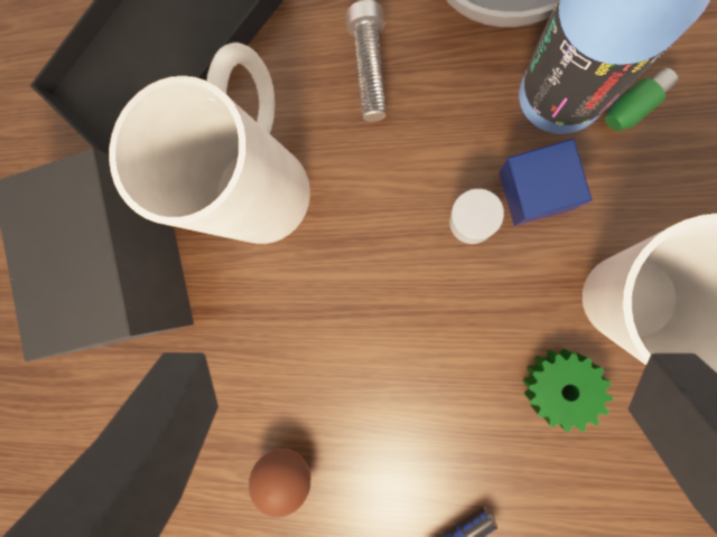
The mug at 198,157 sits 272 millimeters from the camera.
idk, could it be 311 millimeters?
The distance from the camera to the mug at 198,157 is 272 millimeters.
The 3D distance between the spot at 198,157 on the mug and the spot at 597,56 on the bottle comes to 224 millimeters.
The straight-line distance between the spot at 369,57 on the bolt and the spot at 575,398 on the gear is 245 millimeters.
